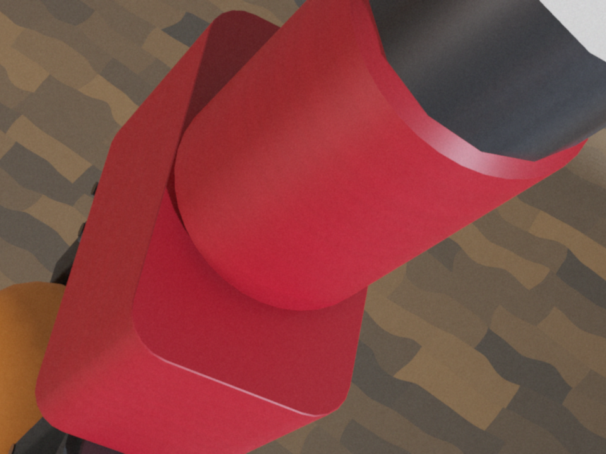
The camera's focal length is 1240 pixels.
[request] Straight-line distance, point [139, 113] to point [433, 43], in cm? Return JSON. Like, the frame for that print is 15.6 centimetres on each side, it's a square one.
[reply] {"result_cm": 13.9}
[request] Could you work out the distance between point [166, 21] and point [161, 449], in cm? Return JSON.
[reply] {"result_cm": 160.1}
